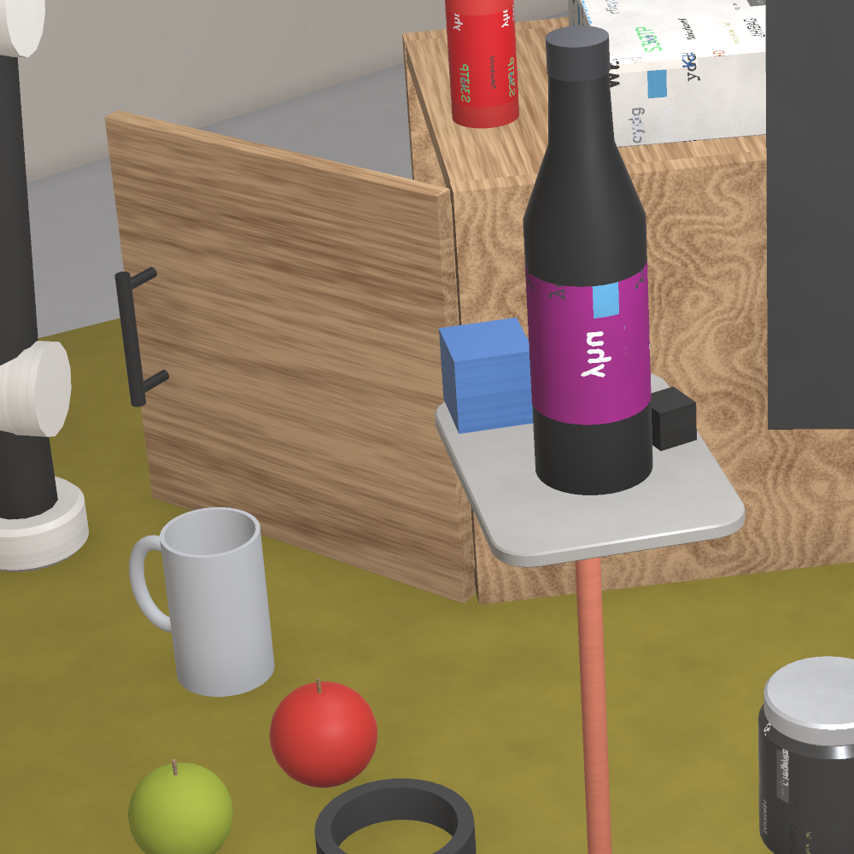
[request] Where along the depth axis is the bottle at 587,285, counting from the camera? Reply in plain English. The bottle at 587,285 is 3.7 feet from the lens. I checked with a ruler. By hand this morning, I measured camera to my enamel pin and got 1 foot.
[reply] The z-distance from the camera to the bottle at 587,285 is 3.7 feet.
